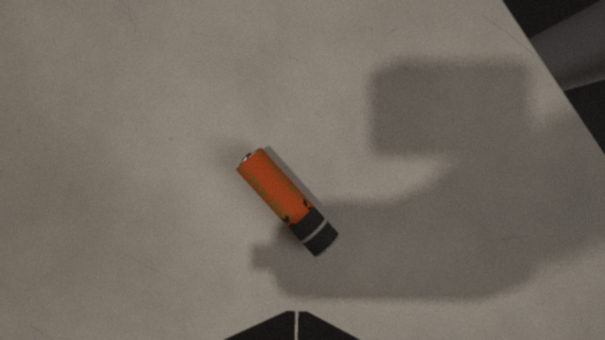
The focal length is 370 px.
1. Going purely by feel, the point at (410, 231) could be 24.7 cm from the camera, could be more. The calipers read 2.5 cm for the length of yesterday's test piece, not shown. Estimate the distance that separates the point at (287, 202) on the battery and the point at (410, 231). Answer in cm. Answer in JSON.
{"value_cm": 5.9}
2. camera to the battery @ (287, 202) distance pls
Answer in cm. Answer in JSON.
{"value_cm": 15}
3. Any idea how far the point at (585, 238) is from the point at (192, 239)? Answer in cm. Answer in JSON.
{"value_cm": 17.7}
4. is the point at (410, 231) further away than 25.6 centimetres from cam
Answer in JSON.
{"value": false}
